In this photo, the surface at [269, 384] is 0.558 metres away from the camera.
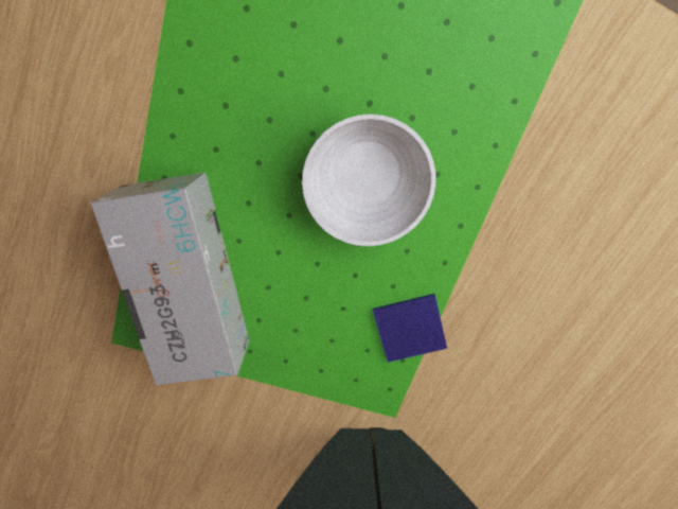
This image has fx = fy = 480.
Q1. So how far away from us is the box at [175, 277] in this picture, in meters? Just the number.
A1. 0.436

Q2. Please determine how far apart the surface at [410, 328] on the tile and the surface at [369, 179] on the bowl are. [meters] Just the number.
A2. 0.172

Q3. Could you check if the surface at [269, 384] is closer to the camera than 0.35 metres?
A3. no

